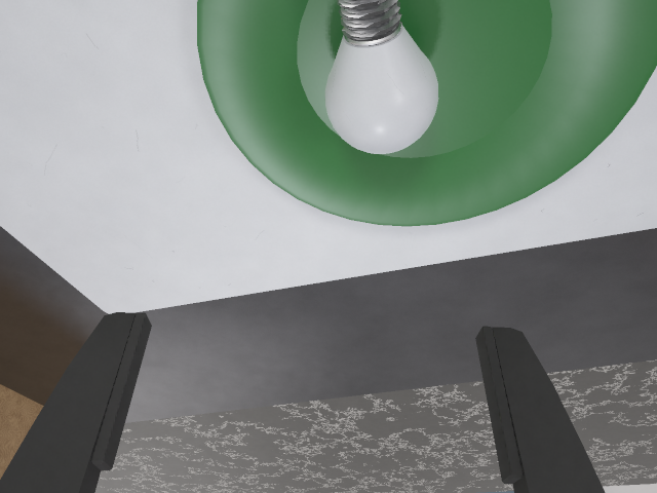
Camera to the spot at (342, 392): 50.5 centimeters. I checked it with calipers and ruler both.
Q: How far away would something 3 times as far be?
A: 151.5 centimeters
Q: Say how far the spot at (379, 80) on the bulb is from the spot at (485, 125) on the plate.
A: Approximately 8.6 centimeters
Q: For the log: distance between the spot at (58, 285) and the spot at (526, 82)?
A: Approximately 35.4 centimeters
